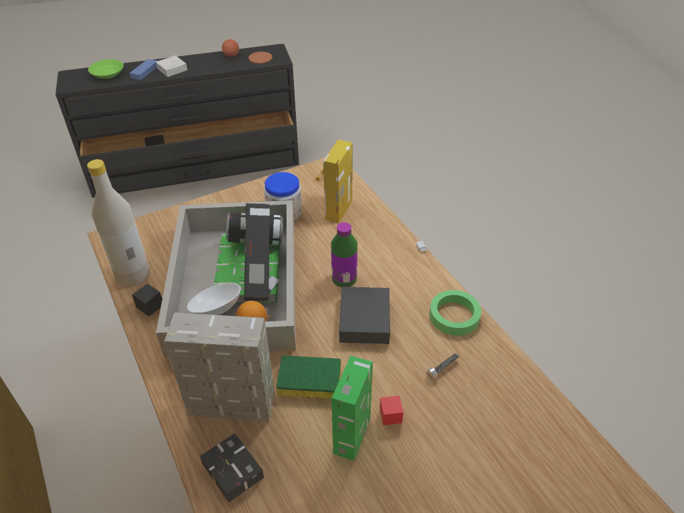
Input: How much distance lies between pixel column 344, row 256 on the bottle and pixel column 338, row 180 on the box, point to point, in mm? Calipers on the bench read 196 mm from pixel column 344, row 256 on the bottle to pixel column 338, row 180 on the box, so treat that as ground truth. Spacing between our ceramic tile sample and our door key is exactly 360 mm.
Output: 196 mm.
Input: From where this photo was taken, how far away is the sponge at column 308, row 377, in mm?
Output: 1075 mm.
